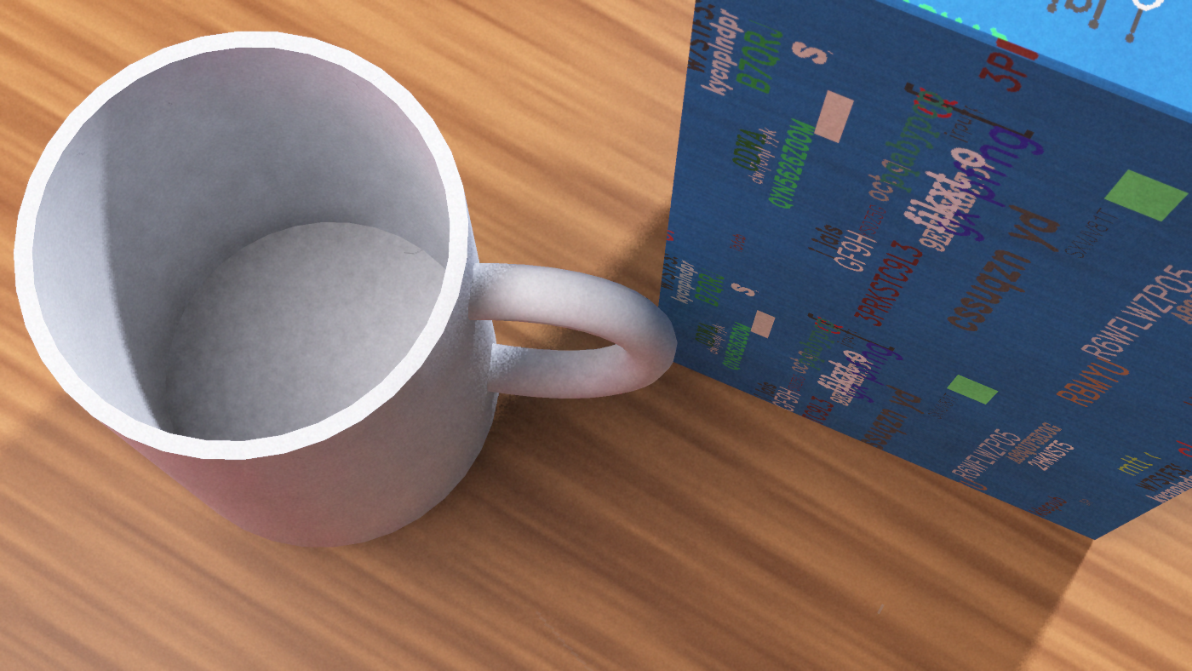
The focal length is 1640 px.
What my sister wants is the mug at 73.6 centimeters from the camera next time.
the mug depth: 36.1 centimeters
